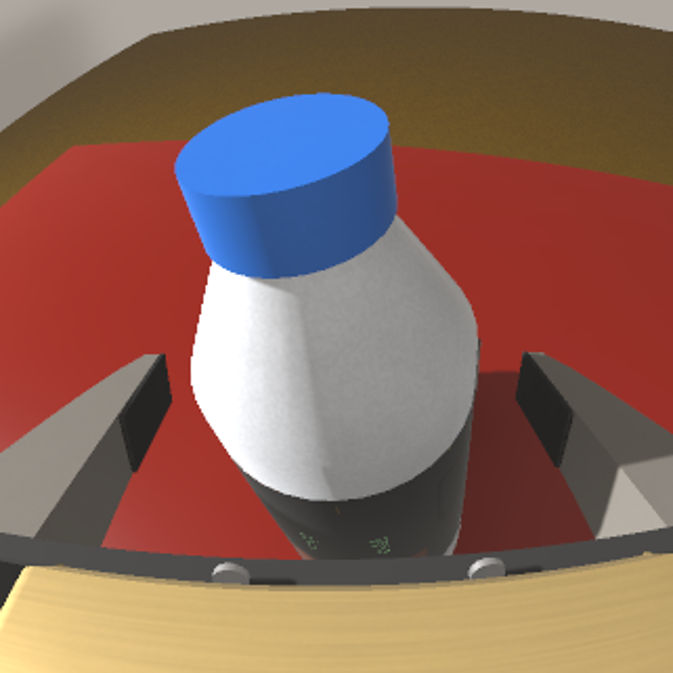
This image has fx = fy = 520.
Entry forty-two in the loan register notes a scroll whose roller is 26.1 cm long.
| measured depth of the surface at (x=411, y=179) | 29.9 cm |
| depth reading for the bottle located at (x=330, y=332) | 7.2 cm |
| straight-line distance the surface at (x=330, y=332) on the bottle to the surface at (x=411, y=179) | 25 cm |
